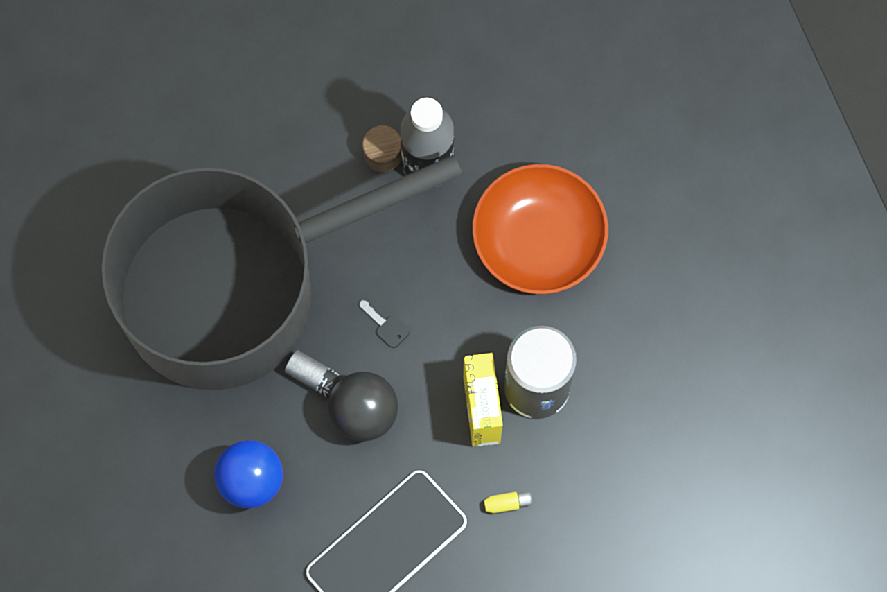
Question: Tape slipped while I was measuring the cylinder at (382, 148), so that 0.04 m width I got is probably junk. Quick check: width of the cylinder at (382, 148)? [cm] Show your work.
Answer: Depth ≈ 236.1 cm
Endpoints: (363, 149), (400, 147)
Apparent size = √((400 − 363)² + (149 − 147)²) = 37 px
Focal length ≈ 2310 px
True size = depth × apparent size / focal length = 236.1 × 37 / 2310 = 3.8 cm
